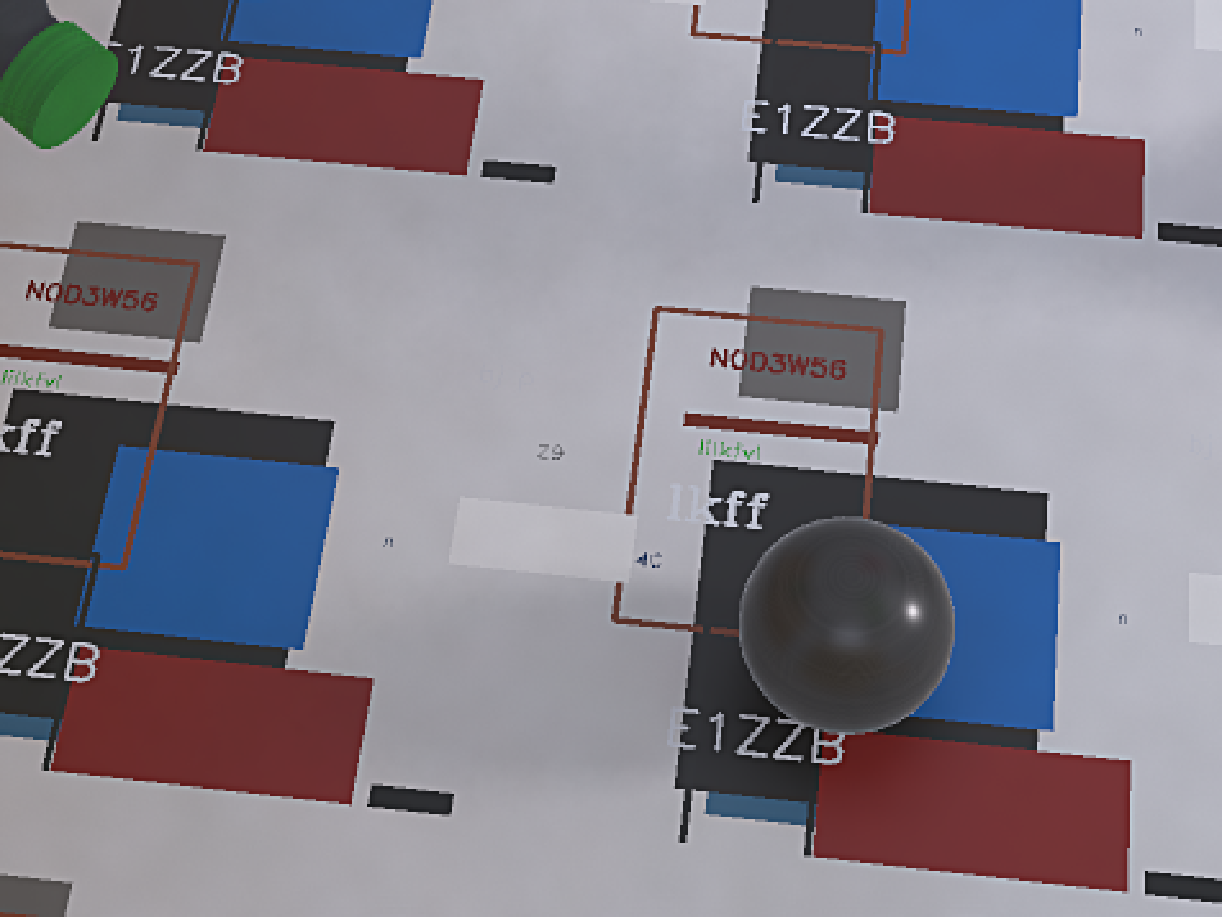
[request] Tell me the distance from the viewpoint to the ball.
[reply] Around 81.4 centimeters.
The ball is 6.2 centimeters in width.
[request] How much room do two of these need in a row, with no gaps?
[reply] It works out to 12.4 centimeters.
